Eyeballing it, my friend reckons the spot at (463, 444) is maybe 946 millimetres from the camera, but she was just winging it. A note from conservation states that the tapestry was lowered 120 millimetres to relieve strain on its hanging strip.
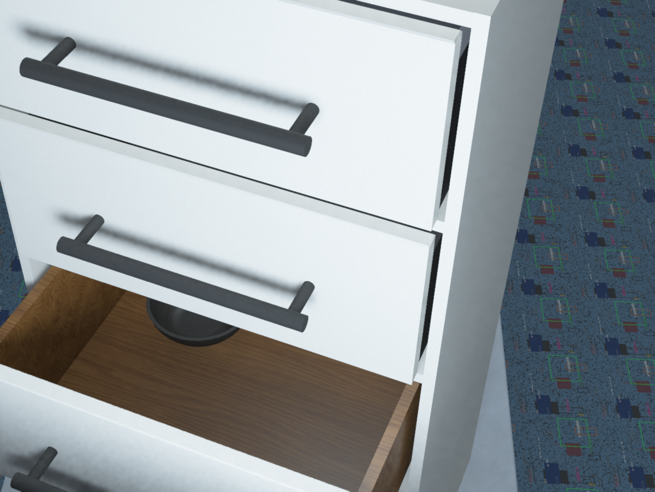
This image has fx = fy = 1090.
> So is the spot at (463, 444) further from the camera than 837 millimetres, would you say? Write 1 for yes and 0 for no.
1
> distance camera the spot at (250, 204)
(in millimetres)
The distance from the camera to the spot at (250, 204) is 647 millimetres.
